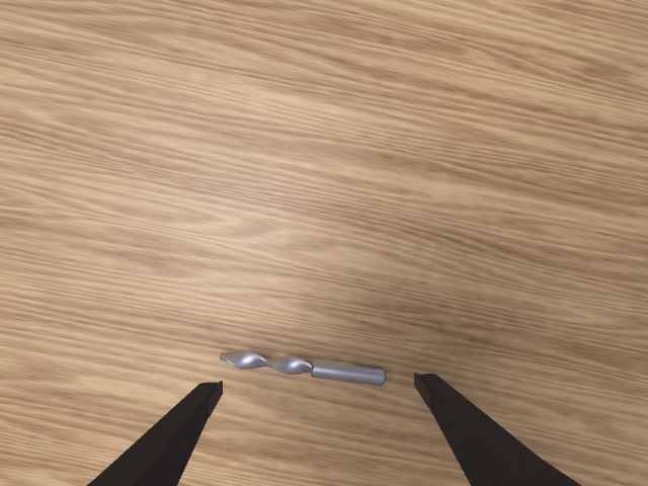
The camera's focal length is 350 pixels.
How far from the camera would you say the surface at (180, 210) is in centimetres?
Close to 16.6cm.
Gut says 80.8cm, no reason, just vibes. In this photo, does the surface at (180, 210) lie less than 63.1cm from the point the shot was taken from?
yes
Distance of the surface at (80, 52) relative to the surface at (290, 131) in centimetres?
Roughly 10.4cm.
